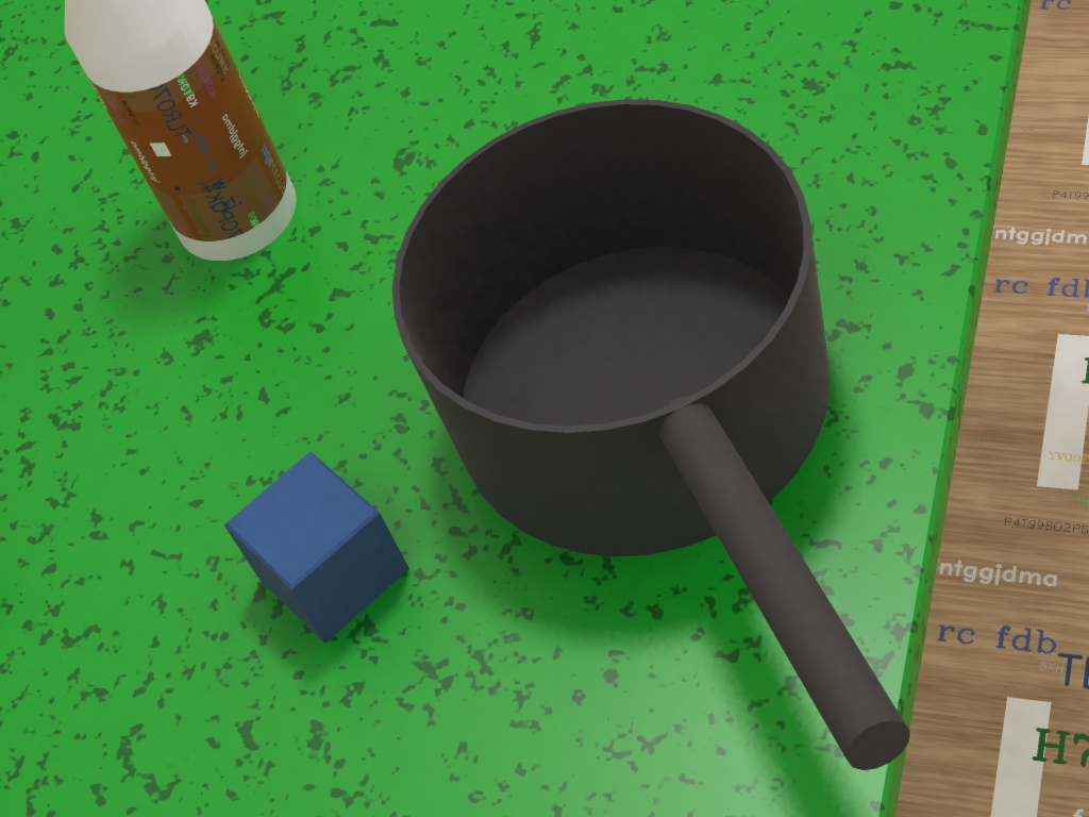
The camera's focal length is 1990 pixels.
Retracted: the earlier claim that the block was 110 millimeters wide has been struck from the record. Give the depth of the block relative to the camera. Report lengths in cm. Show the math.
Real span ≈ 6.4 cm
Edge pixels: (267, 487), (370, 602)
Span in the image = sqrt((370 - 267)^2 + (602 - 487)^2) = 154 px
Distance = focal length * real span / span in the image = 1990 * 6.4 / 154 = 82.7 cm
